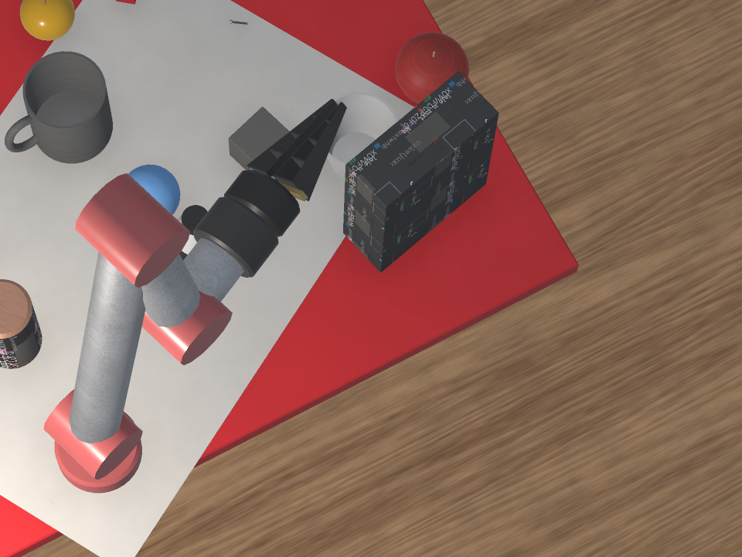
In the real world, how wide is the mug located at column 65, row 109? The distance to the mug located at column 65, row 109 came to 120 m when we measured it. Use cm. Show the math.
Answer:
120 m can't be right, so I'll go by the picture.
Depth ≈ 299.4 cm
Edges: (23, 97), (111, 116)
Apparent span = √((111 - 23)² + (116 - 97)²) = 90 px
Focal length ≈ 2720 px
Physical span = depth · apparent span / focal length = 299.4 · 90 / 2720 = 9.9 cm
